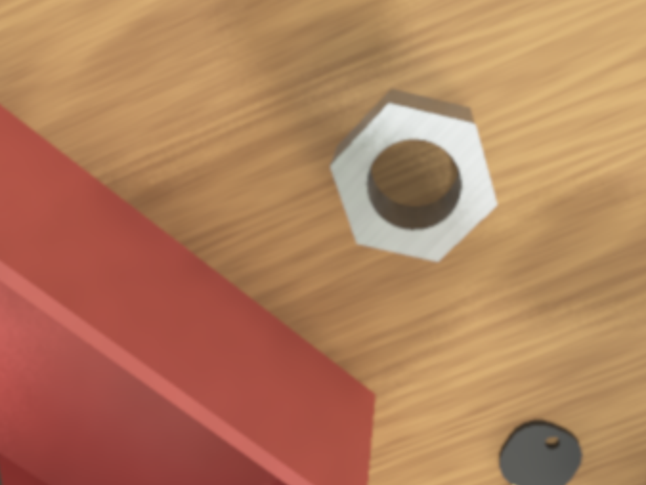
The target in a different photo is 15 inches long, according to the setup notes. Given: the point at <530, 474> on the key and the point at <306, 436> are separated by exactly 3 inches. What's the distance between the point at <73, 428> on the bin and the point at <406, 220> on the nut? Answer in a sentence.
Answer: A string stretched from the point at <73, 428> on the bin to the point at <406, 220> on the nut would measure 4 inches.
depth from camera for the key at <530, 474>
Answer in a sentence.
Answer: Along the camera's viewing axis, the key at <530, 474> is 9 inches out.
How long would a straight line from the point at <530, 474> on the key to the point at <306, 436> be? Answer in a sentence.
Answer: The 3D distance between the point at <530, 474> on the key and the point at <306, 436> comes to 3 inches.
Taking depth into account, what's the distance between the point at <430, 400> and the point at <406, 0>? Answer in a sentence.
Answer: Going straight from the point at <430, 400> to the point at <406, 0> covers 4 inches.
